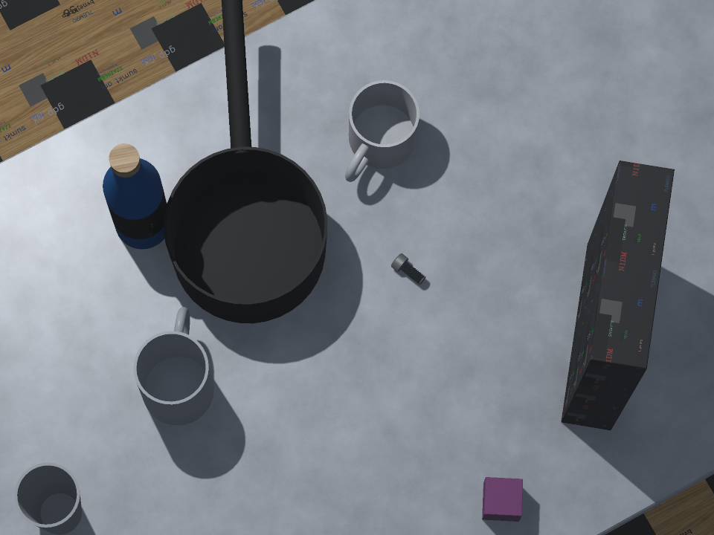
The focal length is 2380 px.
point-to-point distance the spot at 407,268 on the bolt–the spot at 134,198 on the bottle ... 0.32 meters.
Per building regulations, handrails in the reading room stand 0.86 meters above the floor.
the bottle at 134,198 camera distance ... 2.4 meters.
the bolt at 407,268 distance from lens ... 2.54 meters.
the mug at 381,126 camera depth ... 2.59 meters.
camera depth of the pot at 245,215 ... 2.56 meters.
